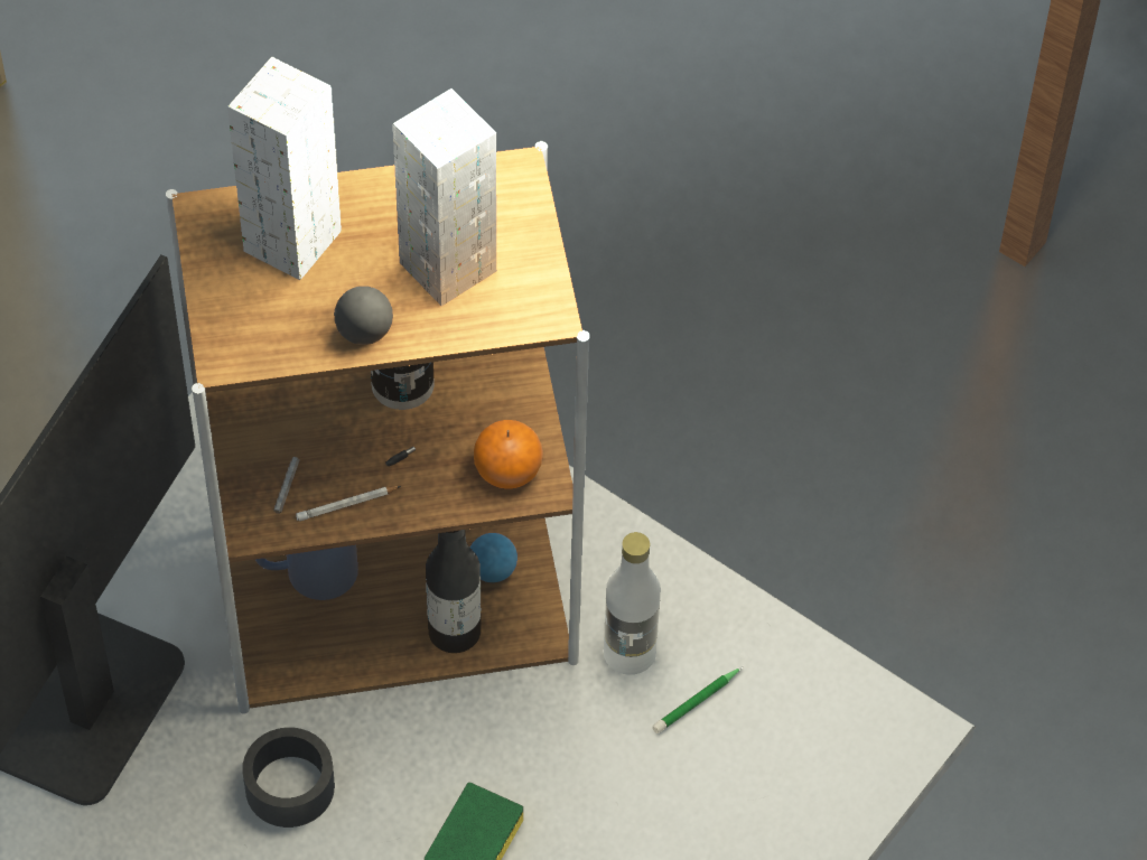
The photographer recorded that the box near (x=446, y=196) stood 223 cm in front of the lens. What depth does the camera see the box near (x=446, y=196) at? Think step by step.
Depth ≈ 223.0 cm (your figure)
So the depth is 223.0 cm.
